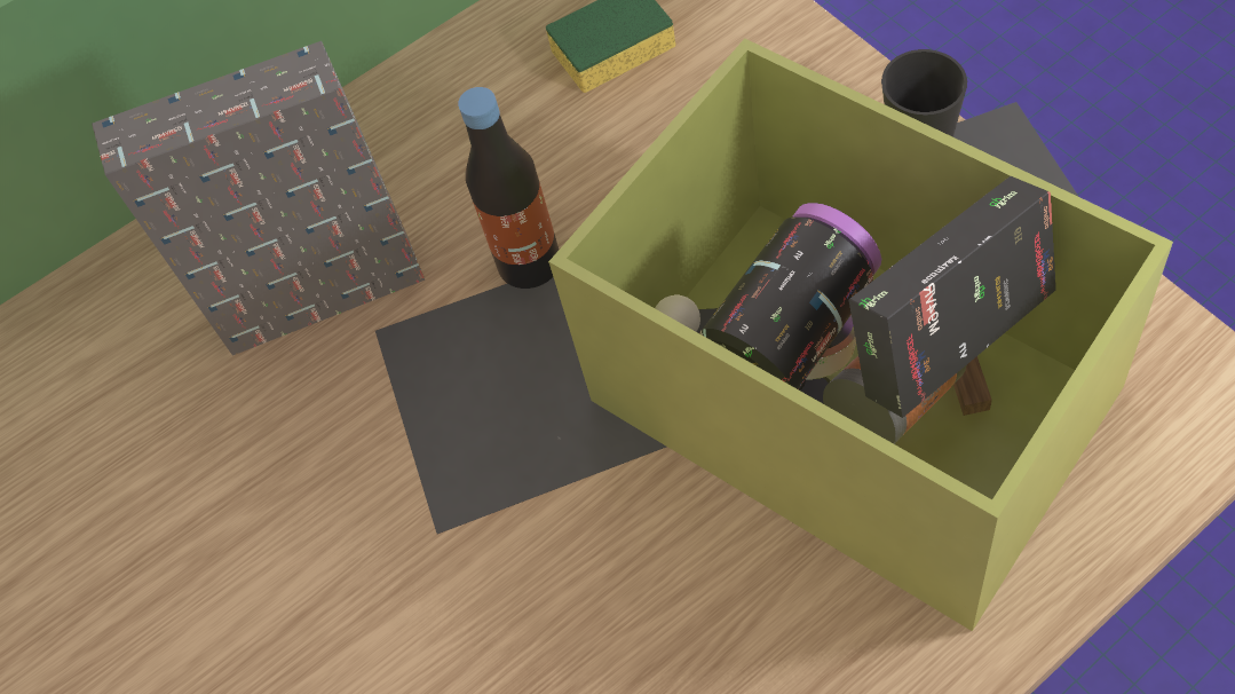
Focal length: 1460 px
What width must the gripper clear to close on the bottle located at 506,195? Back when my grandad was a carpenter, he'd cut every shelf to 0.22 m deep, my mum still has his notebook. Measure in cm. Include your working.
Distance from the camera ≈ 123.4 cm
Edge pixels: (472, 198), (537, 176)
Size in the image = √((537 − 472)² + (198 − 176)²) = 69 px
Physical size = distance from the camera × size in the image ÷ focal length = 123.4 × 69 ÷ 1460 = 5.8 cm
